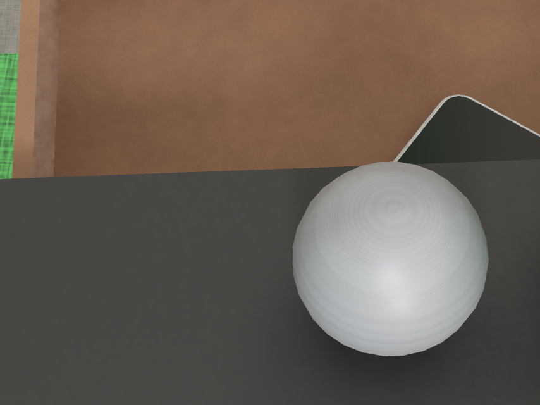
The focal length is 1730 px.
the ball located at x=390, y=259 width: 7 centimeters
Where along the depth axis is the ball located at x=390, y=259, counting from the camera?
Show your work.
Real size ~ 7.0 cm (from the question)
Opposite edges: (293, 258), (488, 258)
Size in the image = 488 - 293 = 195 px
Depth = focal length * real size / size in the image = 1730 * 7.0 / 195 = 62.1 cm
